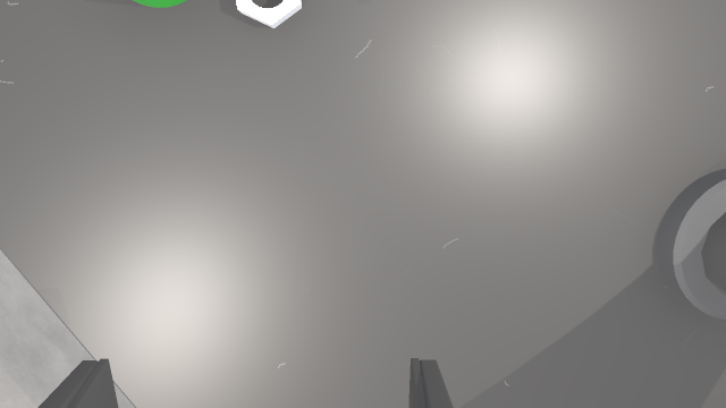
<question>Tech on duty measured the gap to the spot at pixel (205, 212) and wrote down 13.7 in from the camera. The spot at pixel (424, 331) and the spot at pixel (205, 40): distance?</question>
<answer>8.8 in</answer>
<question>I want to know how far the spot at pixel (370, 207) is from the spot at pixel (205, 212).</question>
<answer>3.9 in</answer>
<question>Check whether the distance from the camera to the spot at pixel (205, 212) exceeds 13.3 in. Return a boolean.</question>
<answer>true</answer>
